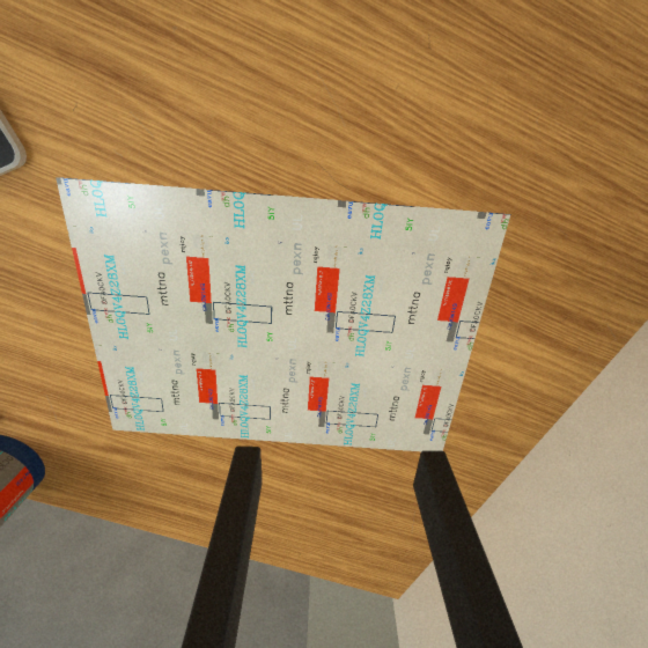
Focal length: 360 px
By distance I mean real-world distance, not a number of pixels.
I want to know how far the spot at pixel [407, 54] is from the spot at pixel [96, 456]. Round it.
40 centimetres

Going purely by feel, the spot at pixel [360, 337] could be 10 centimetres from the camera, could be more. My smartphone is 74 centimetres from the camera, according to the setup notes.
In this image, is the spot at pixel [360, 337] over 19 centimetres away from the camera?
Yep

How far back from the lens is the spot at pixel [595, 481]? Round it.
26 centimetres

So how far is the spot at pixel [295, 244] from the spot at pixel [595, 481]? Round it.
27 centimetres

